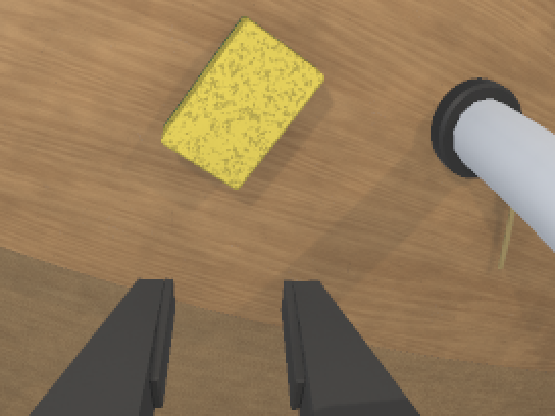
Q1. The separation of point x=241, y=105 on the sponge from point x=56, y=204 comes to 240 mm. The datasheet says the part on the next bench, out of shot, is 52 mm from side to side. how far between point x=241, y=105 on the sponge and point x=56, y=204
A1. 240 mm.

